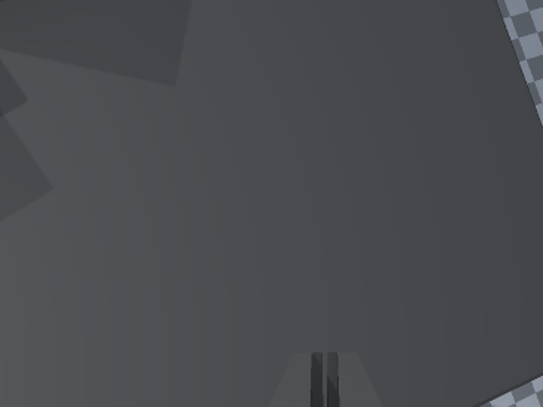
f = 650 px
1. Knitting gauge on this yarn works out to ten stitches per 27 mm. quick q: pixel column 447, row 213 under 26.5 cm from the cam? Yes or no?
yes
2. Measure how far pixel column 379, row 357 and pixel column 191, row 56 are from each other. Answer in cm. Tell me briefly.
Around 11.7 cm, point to point.
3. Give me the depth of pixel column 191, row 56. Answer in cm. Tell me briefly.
About 21.6 cm from the camera.
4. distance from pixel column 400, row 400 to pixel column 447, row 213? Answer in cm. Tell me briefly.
approx 6.5 cm
